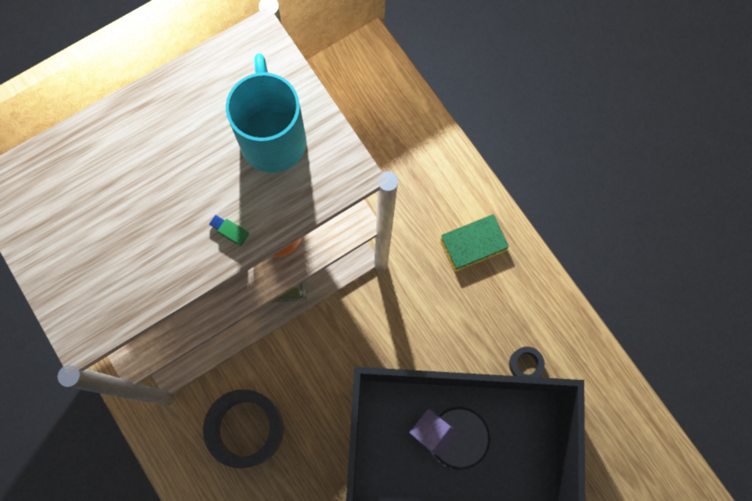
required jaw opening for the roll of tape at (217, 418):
0.11m
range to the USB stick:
0.78m
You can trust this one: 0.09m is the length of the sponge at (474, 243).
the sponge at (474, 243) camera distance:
1.17m
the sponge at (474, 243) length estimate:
0.09m
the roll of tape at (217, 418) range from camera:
1.09m
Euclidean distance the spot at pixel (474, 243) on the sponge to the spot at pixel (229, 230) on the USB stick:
0.48m
